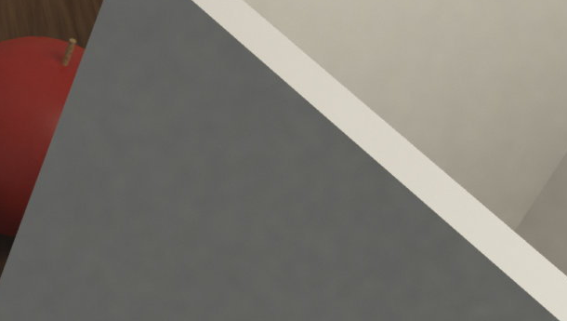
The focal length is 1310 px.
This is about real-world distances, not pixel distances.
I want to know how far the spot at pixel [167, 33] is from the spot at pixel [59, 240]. 5 centimeters
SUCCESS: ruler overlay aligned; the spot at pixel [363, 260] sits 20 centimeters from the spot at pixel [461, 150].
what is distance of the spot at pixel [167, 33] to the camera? It's 22 centimeters away.
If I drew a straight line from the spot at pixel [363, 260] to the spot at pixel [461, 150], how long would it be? It comes to 20 centimeters.
